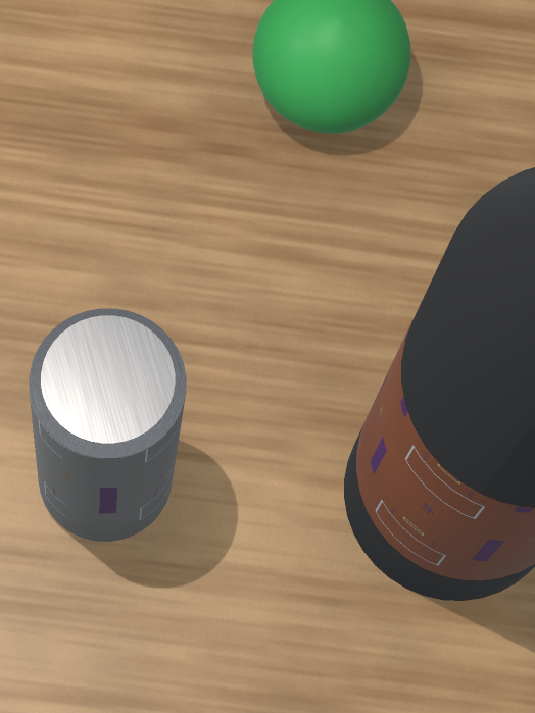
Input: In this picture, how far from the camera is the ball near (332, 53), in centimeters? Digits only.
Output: 77.9
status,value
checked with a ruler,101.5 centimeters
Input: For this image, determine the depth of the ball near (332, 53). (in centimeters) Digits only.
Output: 101.5
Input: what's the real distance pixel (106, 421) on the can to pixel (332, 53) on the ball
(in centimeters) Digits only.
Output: 27.2
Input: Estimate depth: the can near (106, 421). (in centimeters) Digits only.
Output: 84.6
